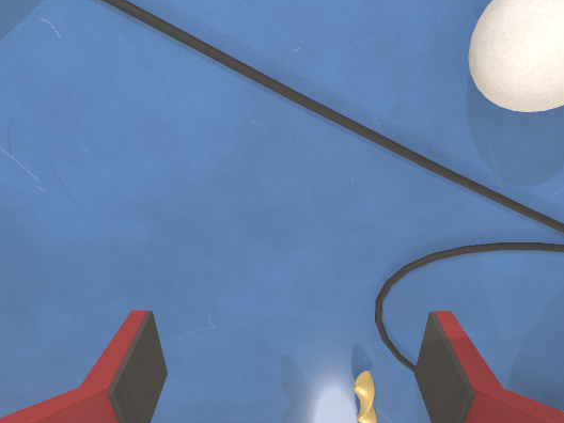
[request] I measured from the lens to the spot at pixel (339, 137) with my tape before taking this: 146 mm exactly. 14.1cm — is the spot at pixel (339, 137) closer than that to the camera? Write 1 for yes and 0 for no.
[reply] 0
